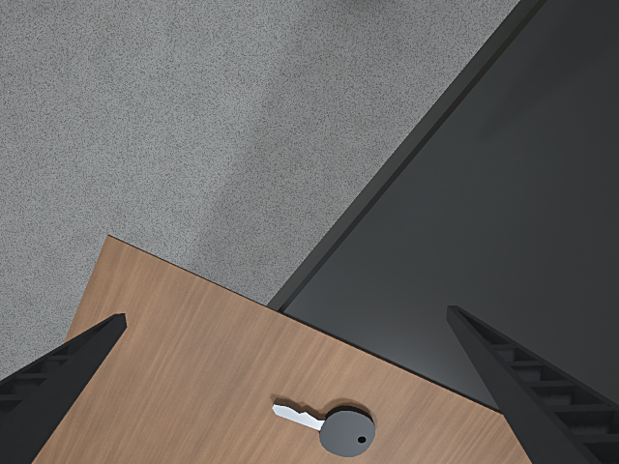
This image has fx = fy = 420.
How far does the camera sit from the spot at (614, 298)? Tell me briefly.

The spot at (614, 298) is at a depth of 18.8 cm.

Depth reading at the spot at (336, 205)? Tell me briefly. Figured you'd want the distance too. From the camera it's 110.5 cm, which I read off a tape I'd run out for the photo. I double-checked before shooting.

The spot at (336, 205) has a depth from the camera of 110.5 cm.

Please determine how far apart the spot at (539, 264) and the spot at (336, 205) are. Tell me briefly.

The straight-line distance between the spot at (539, 264) and the spot at (336, 205) is 92.7 cm.

